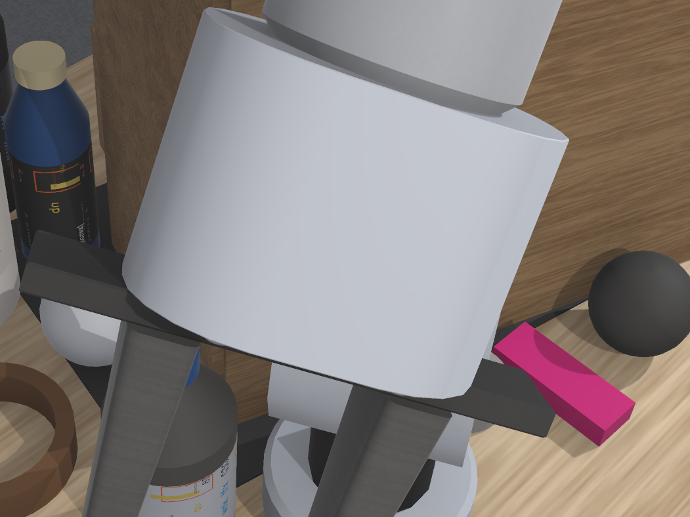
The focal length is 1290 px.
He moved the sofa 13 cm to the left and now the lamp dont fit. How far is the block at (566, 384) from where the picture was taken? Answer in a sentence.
The depth of the block at (566, 384) is 79 cm.
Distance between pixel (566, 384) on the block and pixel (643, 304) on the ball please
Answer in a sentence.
As the crow flies, pixel (566, 384) on the block to pixel (643, 304) on the ball is 6.6 cm.
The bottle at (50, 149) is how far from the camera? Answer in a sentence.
Relative to the camera, the bottle at (50, 149) sits at a depth of 76.4 cm.
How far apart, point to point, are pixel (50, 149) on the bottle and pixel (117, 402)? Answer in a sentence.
The direct distance between pixel (50, 149) on the bottle and pixel (117, 402) works out to 55.2 cm.
